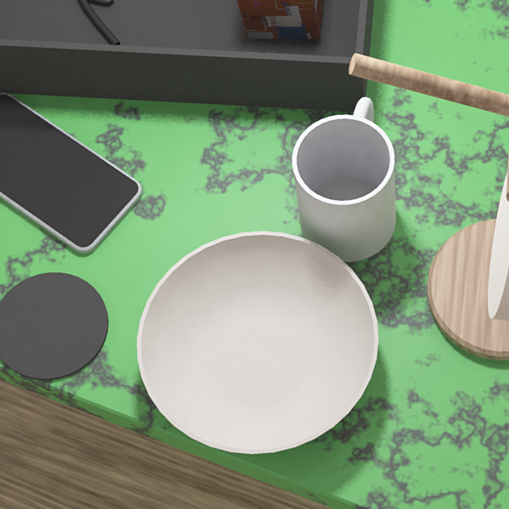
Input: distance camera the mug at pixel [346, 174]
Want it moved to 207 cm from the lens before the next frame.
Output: Roughly 149 cm.
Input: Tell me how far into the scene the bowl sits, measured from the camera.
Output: It's roughly 143 cm from the lens.
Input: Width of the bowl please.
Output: 18 cm
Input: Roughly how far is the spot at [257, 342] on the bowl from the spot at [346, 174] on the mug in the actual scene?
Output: Estimated: 16 cm.
